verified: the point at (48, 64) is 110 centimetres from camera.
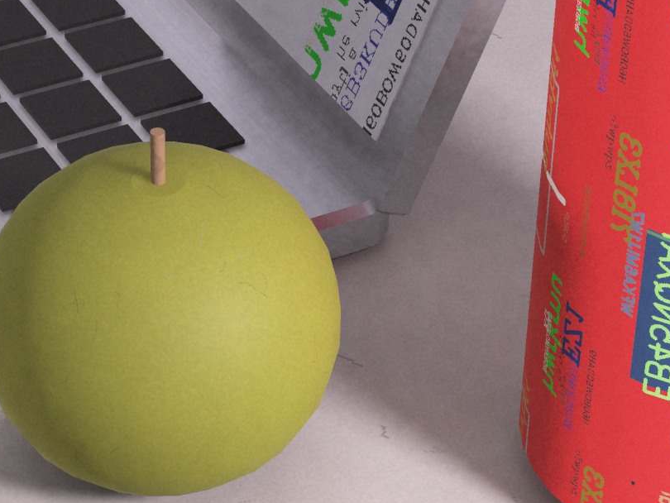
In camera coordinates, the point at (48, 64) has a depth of 110 centimetres.
